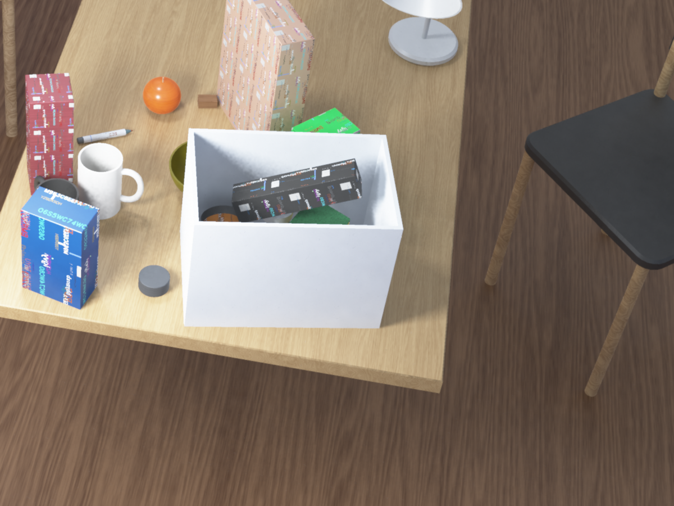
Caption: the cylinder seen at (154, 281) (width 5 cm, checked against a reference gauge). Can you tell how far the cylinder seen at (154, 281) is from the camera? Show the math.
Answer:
Actual span = 5.0 cm, as given
Endpoints: (138, 281), (169, 281)
Span in pixels = 169 − 138 = 31 px
Focal length ≈ 1490 px
Distance = focal length × actual span ÷ span in pixels = 1490 × 5.0 ÷ 31 = 240.3 cm
